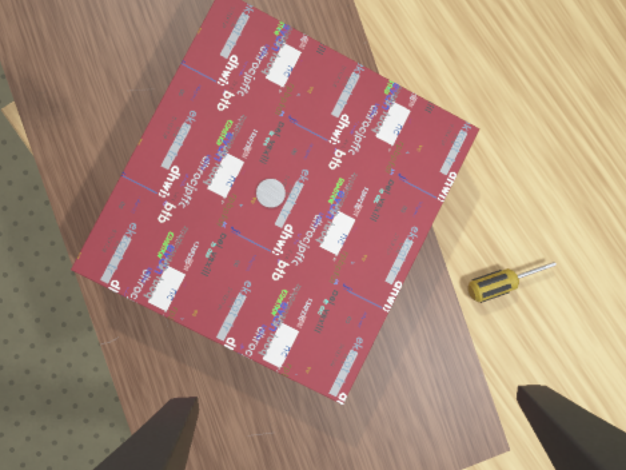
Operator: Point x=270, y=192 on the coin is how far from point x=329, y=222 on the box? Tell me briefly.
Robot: Roughly 51 mm in a straight line.
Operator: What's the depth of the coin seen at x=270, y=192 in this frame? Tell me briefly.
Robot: Somewhere near 375 mm.
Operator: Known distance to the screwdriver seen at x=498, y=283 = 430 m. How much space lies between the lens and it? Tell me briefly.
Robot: That 430 m doesn't fit this picture. I'd estimate 431 mm.
